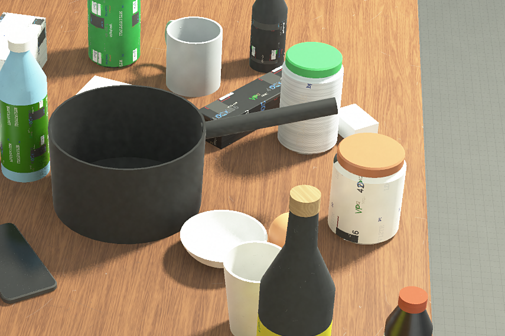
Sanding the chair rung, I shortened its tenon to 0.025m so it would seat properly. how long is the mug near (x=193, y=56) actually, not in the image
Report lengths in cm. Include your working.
Distance from the camera ≈ 215.2 cm
Edge pixels: (193, 16), (193, 96)
Span in the image = 96 − 16 = 80 px
Focal length ≈ 1480 px
True span = distance from the camera × span in the image ÷ focal length = 215.2 × 80 ÷ 1480 = 11.6 cm
